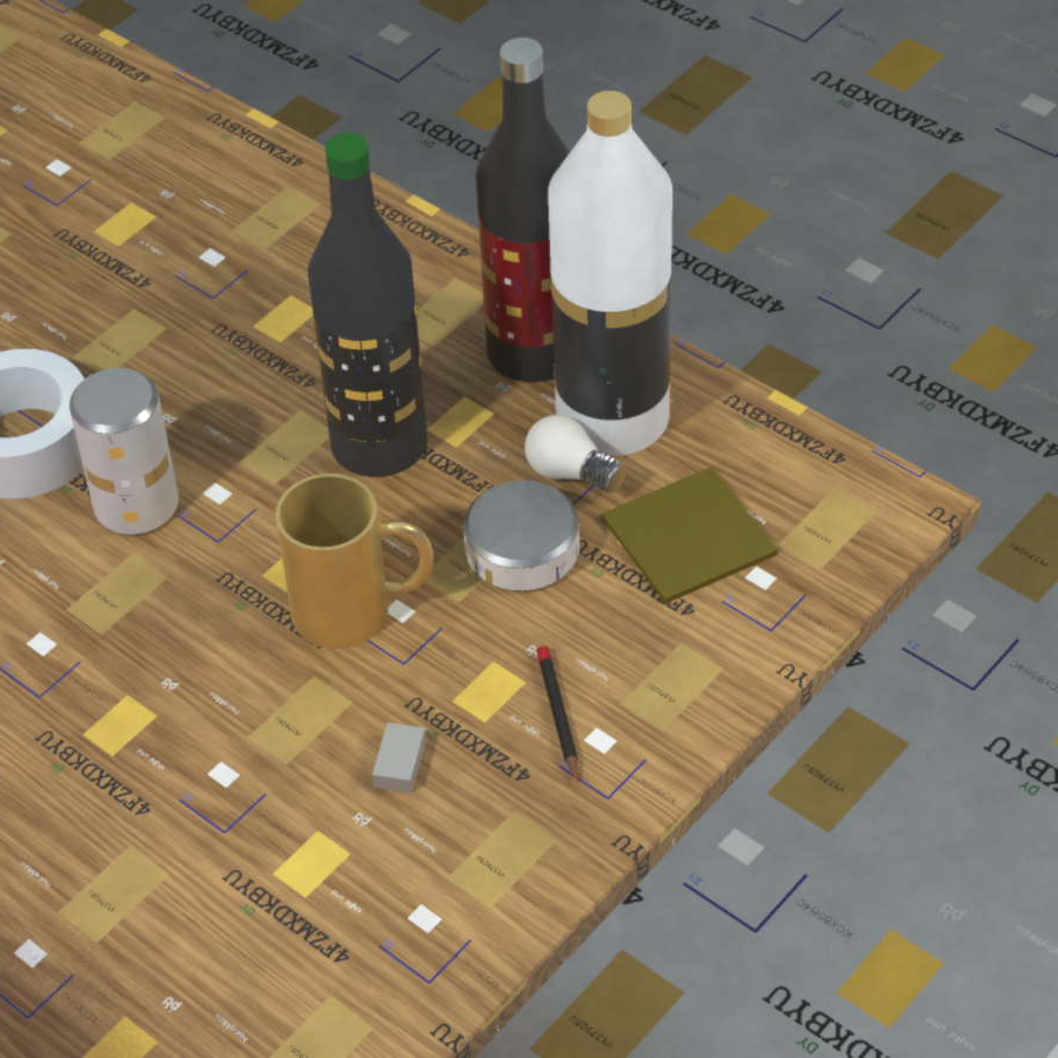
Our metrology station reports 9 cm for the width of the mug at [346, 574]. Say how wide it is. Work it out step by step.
Real span ~ 9.0 cm (as stated)
So the width is 9.0 cm.
